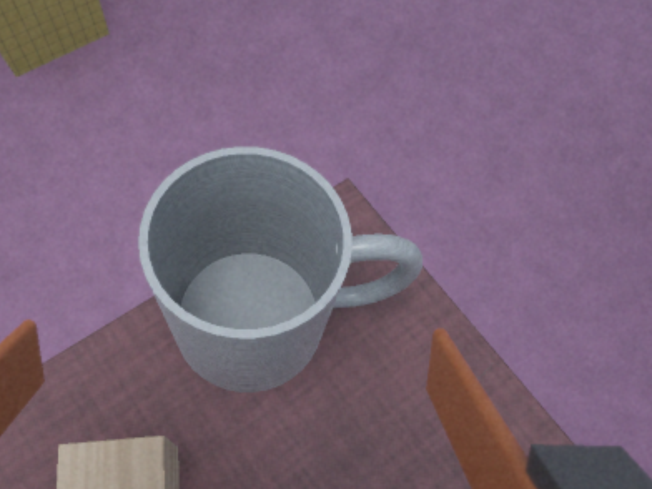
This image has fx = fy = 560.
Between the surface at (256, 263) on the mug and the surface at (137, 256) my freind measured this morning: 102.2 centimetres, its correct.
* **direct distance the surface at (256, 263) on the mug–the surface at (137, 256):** 102.2 centimetres
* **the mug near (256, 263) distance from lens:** 29 centimetres
